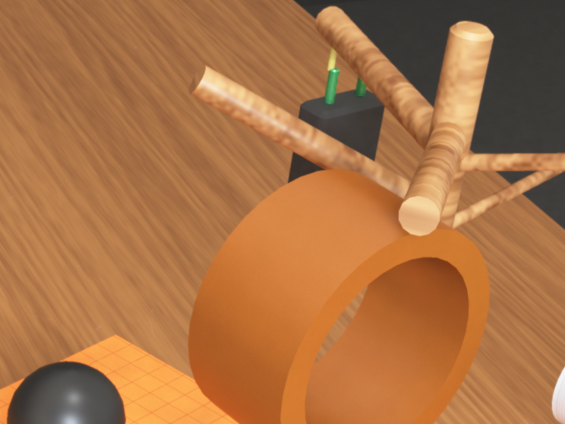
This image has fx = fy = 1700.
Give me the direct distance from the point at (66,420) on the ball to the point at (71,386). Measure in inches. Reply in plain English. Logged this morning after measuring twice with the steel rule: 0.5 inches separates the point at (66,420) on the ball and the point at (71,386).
Based on your figure, 0.5 inches.
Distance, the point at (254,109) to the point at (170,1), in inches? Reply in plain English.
24.7 inches
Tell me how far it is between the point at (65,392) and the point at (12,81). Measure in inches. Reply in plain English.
Straight line: 14.6 inches.
